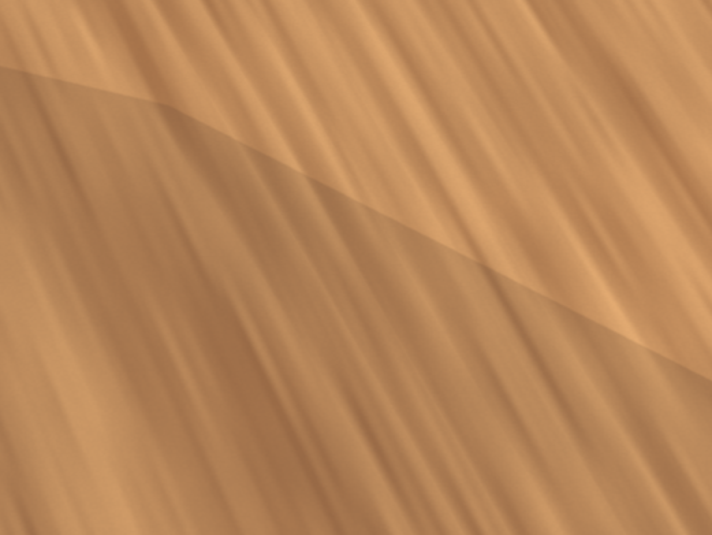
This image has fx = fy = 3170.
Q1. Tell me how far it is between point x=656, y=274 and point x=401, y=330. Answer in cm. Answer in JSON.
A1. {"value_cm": 5}

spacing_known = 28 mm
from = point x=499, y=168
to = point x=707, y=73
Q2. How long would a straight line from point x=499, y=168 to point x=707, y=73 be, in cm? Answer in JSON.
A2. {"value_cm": 2.8}

